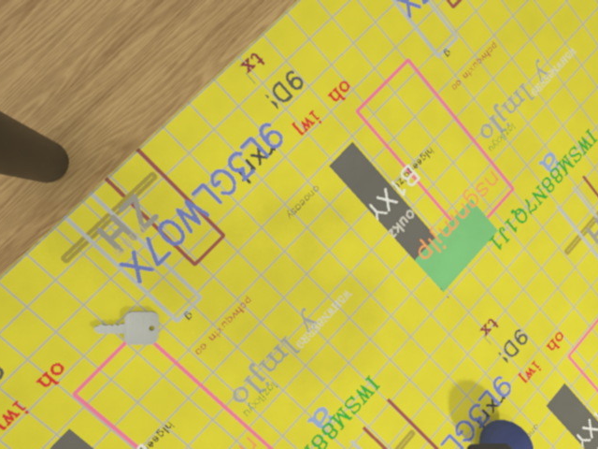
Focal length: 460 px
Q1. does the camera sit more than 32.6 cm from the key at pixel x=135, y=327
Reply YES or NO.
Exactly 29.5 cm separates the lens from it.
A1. NO

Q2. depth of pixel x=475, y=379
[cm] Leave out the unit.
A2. 36.9

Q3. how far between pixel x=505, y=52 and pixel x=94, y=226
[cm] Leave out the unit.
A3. 33.3

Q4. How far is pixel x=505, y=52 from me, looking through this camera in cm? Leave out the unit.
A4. 36.6

